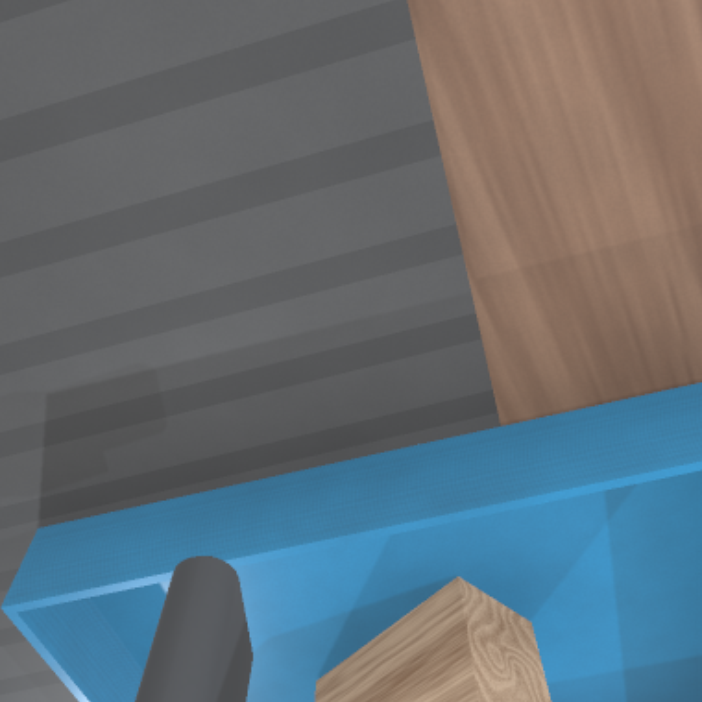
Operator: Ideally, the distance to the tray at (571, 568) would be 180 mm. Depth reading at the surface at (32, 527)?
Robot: approx. 238 mm
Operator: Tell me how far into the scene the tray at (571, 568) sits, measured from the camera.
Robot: approx. 246 mm
